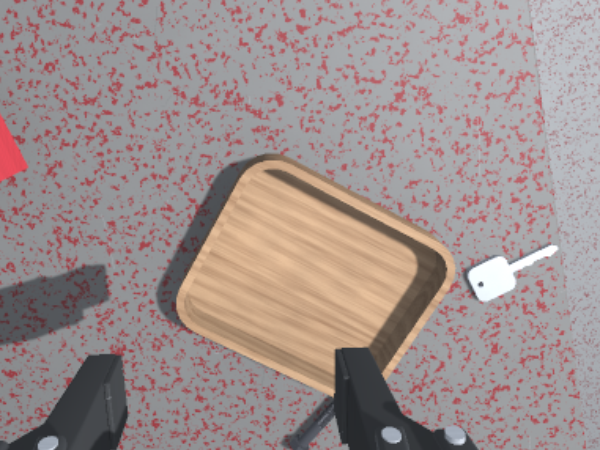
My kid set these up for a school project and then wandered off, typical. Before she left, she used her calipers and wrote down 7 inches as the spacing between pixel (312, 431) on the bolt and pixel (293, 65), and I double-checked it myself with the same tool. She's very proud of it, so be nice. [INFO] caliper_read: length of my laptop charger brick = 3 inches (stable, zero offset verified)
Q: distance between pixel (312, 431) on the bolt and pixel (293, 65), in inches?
7
